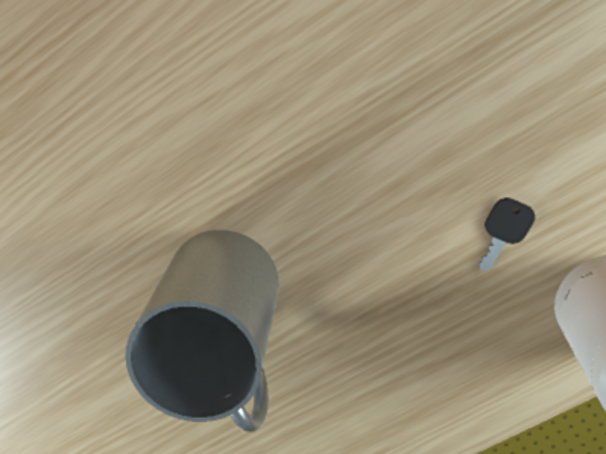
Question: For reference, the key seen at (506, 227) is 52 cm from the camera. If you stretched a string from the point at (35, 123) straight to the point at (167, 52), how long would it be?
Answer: The vector from the point at (35, 123) to the point at (167, 52) has a length of 10.5 cm.

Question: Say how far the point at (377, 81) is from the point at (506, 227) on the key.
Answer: Measured in 3D, the distance from the point at (506, 227) on the key to the point at (377, 81) is 13 cm.

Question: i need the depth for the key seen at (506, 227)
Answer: In camera coordinates, the key seen at (506, 227) has a depth of 52 cm.

